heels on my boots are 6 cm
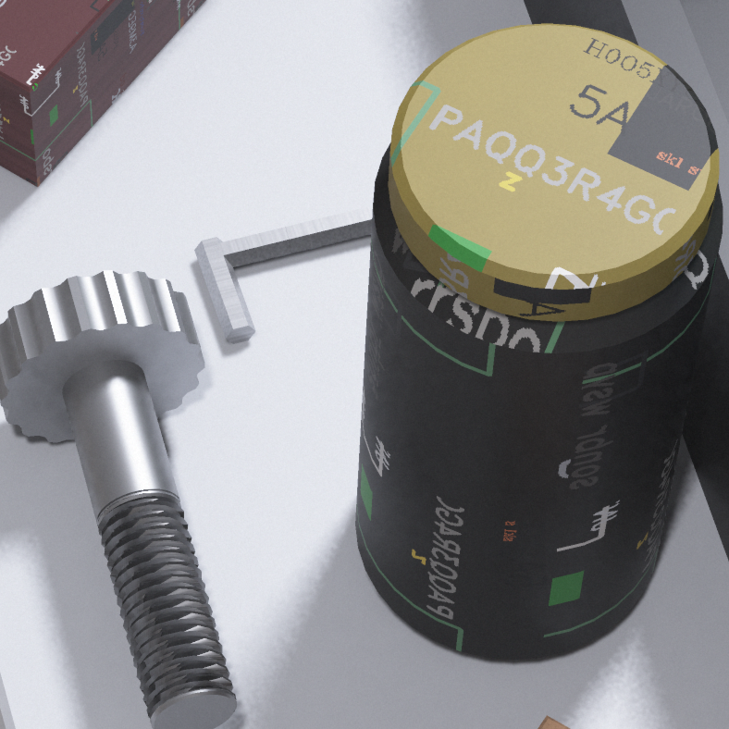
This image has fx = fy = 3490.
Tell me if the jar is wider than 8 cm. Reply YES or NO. NO
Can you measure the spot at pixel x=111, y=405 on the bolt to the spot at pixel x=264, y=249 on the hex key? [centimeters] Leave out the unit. 8
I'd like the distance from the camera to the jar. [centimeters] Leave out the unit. 68
